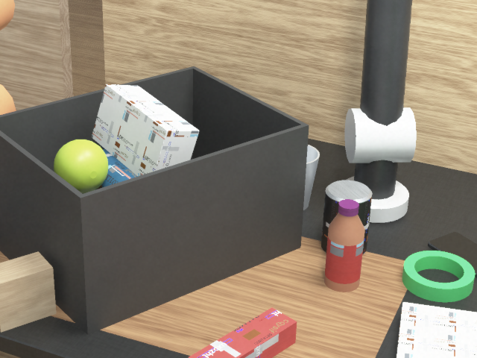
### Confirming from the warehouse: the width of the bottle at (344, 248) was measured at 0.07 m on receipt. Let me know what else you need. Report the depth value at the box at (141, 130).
1.97 m

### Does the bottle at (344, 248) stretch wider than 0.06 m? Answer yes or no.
yes

